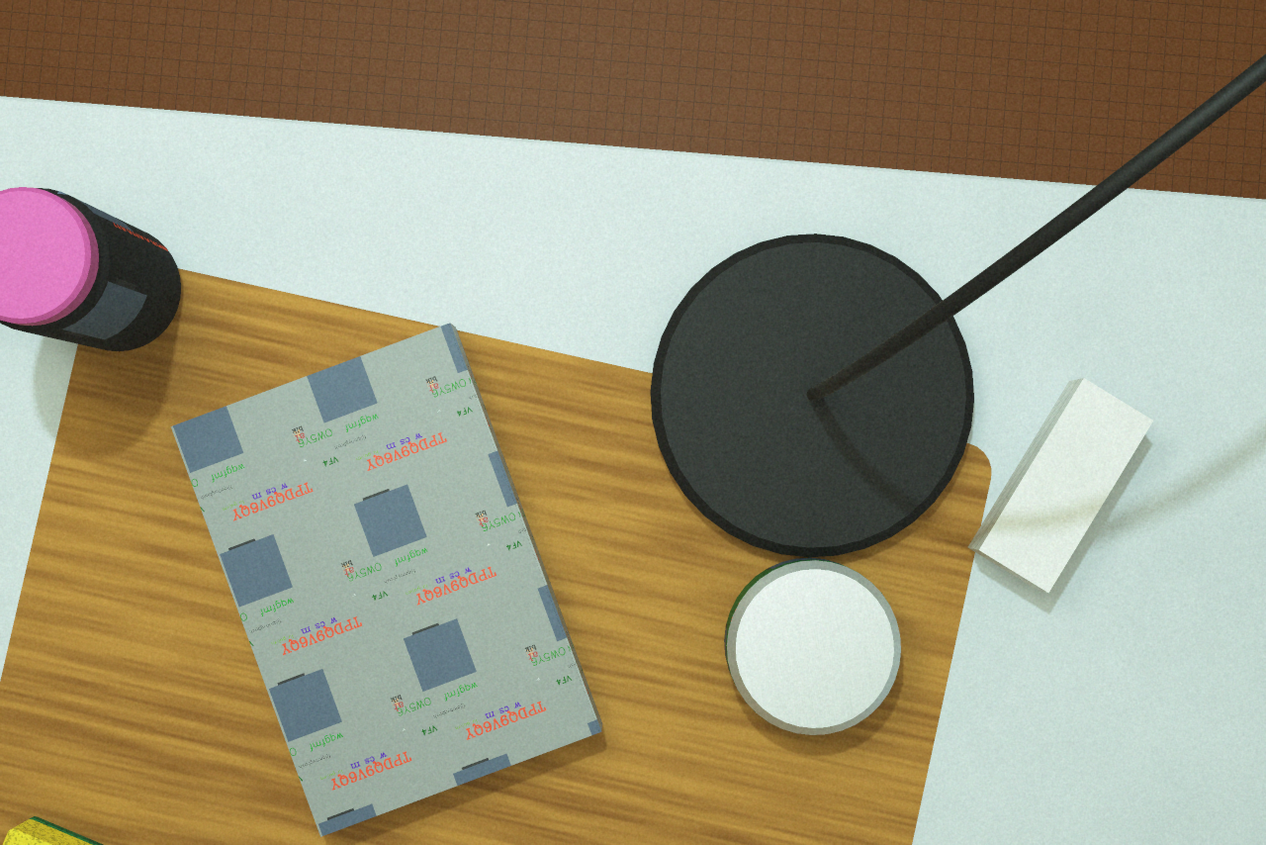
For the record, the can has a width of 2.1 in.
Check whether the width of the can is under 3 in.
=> Yes
